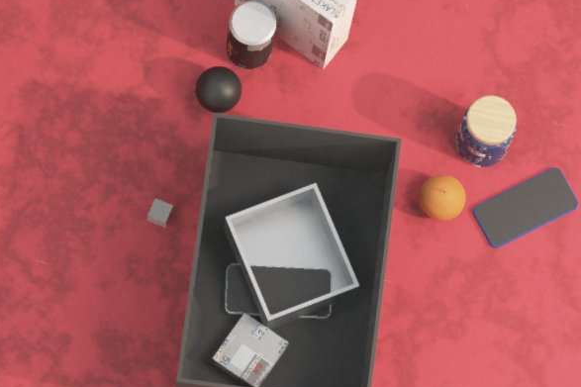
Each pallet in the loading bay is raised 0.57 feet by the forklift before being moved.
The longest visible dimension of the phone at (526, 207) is 0.5 feet.
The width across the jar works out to 0.2 feet.
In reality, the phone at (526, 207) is 0.2 feet wide.
